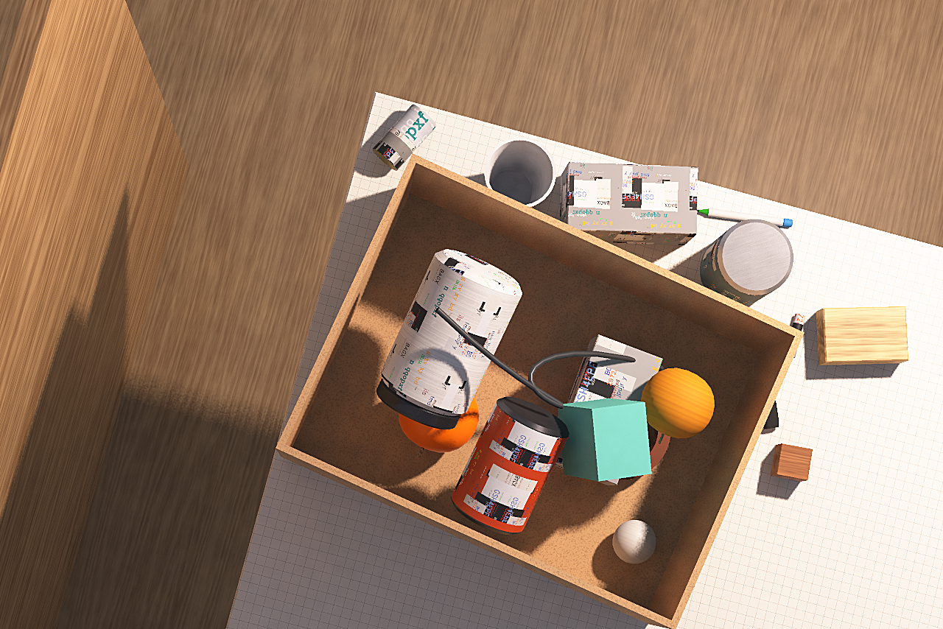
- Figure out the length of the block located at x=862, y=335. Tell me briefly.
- Maybe 0.3 feet.
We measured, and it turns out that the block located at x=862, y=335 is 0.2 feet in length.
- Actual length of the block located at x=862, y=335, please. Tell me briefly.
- 0.2 feet.
